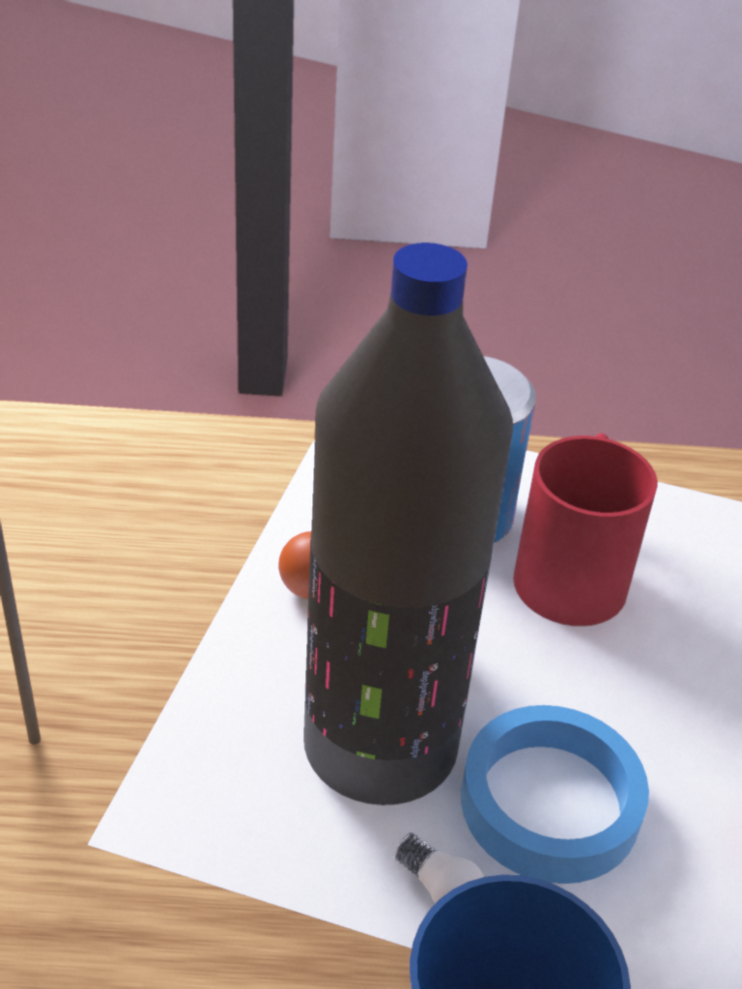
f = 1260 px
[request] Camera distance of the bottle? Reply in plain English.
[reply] Approximately 550 mm.
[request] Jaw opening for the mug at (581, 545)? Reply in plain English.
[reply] Just about 72 mm.
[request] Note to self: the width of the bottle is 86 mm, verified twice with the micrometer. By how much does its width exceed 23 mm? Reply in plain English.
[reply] Going by the figure you gave, it's 63 mm.
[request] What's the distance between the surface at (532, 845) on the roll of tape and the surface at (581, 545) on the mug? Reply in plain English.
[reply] 186 mm
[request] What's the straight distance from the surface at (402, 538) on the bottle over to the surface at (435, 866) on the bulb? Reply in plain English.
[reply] I get 186 mm.
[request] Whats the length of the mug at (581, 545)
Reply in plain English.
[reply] 120 mm end to end.
